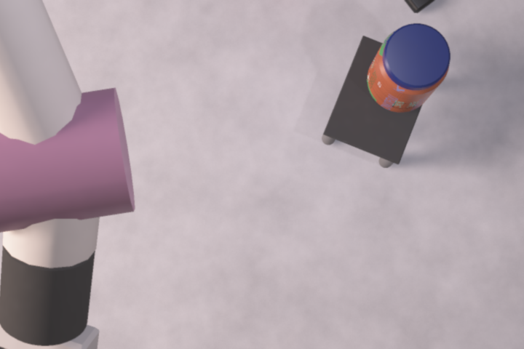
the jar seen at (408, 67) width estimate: 65 millimeters
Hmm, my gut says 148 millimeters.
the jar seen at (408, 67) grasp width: 65 millimeters
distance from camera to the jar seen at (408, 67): 1097 millimeters
